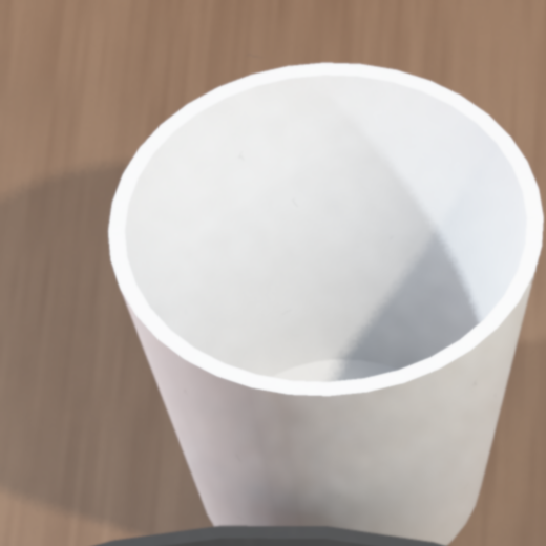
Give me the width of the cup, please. 78 millimetres
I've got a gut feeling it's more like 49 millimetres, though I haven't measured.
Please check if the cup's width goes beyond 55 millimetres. yes
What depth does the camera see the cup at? 912 millimetres
